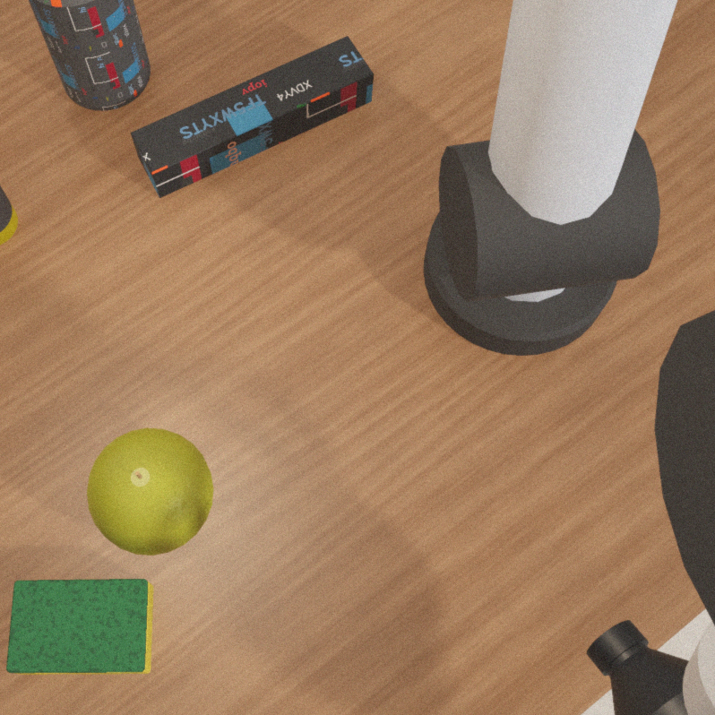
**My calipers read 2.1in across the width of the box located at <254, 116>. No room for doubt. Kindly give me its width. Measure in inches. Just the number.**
2.1

